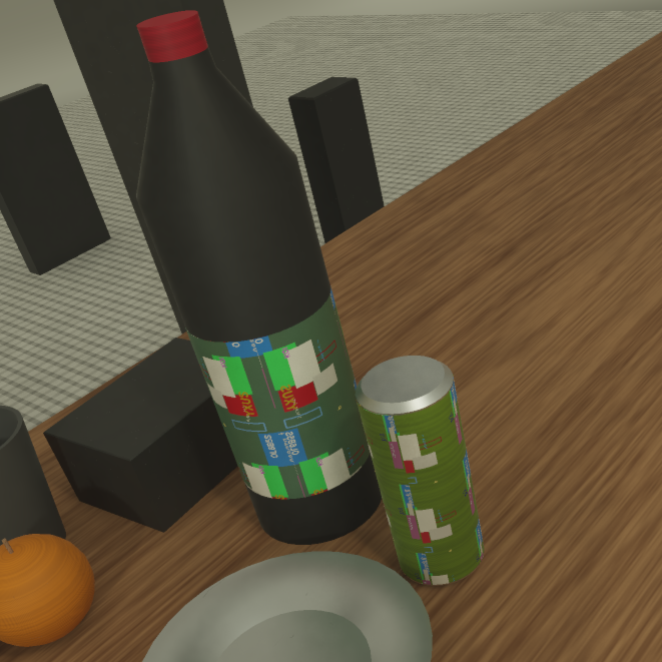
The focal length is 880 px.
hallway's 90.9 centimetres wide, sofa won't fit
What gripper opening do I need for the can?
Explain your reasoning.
Distance from the camera ~ 48.4 cm
Edge pixels: (377, 478), (468, 462)
Apparent span = sqrt((468 - 377)**2 + (478 - 462)**2) = 92 px
Physical span = distance from the camera * apparent span / focal length = 48.4 * 92 / 880 = 5.1 cm
